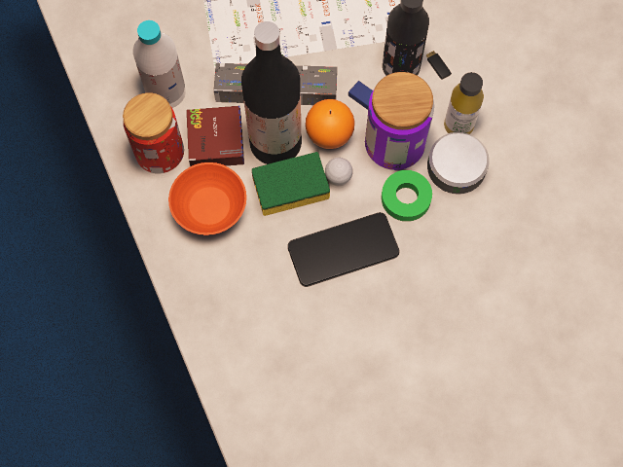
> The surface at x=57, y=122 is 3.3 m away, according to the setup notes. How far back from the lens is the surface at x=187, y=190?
1.96 m
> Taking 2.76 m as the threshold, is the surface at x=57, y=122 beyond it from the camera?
Yes
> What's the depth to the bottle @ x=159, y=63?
1.88 m
